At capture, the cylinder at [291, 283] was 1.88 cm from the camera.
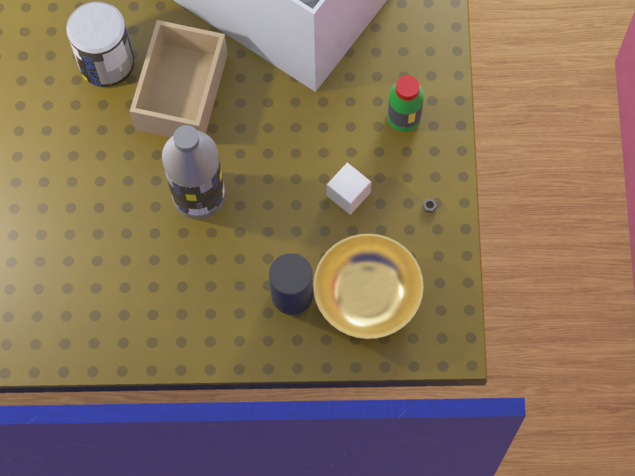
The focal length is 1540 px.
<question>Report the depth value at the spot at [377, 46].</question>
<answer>About 2.08 metres.</answer>
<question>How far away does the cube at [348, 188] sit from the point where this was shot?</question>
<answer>About 1.97 metres.</answer>
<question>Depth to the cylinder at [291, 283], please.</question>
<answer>That 1.88 cm doesn't fit this picture. I'd estimate 1.88 metres.</answer>
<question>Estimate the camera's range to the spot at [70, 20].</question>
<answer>About 1.97 metres.</answer>
